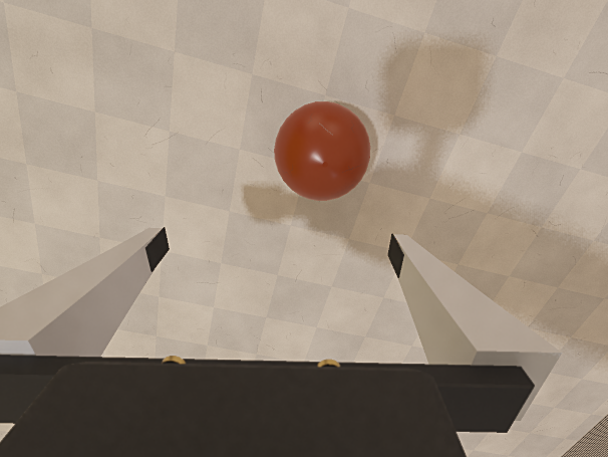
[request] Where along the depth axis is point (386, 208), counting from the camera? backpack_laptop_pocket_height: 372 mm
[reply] 227 mm
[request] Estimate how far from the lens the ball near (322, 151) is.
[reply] 153 mm
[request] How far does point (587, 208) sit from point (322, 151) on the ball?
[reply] 219 mm
